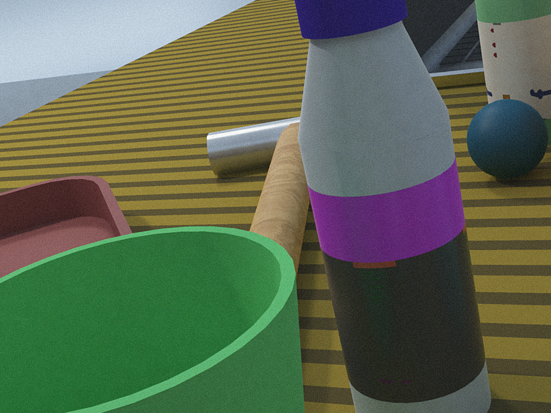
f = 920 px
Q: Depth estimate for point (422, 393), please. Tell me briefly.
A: The distance between the lens and point (422, 393) is 0.272 metres.
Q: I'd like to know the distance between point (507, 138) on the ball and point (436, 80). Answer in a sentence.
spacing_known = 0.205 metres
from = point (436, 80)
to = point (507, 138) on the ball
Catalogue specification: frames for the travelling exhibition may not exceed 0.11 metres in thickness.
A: As the crow flies, point (507, 138) on the ball to point (436, 80) is 0.205 metres.
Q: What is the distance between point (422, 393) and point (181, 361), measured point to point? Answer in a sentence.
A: The segment joining point (422, 393) and point (181, 361) has a length of 0.073 metres.
